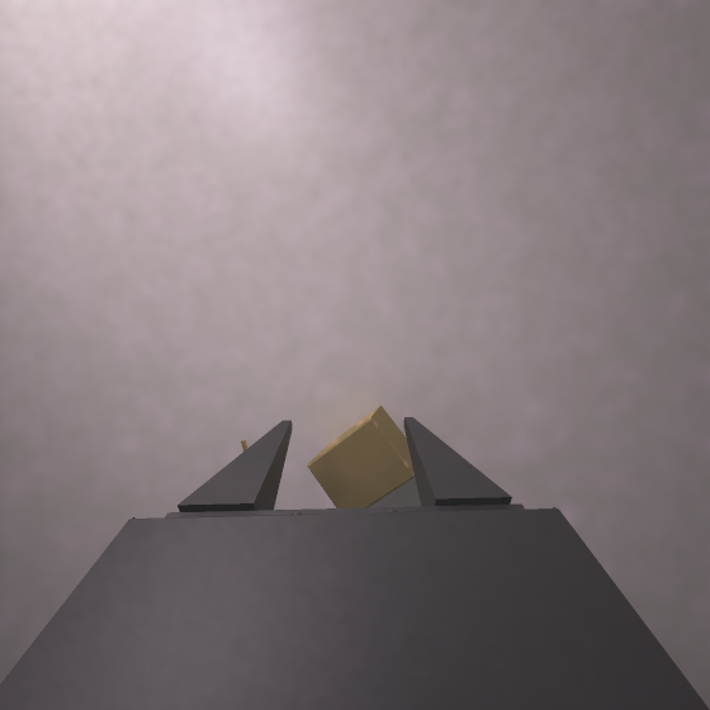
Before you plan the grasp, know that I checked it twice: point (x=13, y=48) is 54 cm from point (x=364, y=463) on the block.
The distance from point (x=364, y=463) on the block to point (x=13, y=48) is 54 cm.
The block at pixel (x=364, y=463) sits 18 cm from the camera.
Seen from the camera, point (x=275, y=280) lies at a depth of 23 cm.
